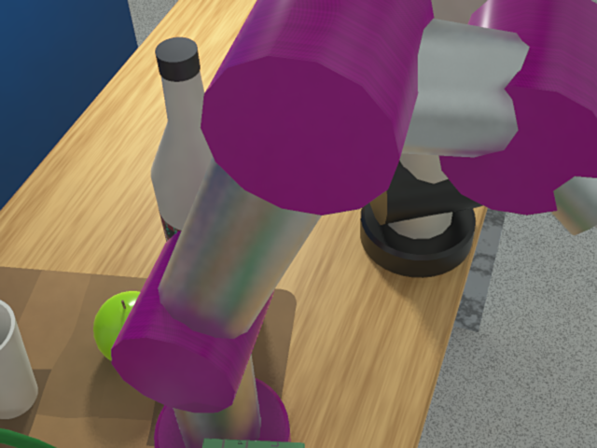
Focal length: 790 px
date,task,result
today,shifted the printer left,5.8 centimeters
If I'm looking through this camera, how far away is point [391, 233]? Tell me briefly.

Estimated at 78.7 centimeters.

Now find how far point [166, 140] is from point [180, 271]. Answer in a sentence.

That's roughly 17.3 centimeters.

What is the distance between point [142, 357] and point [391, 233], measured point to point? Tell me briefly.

approx 35.3 centimeters

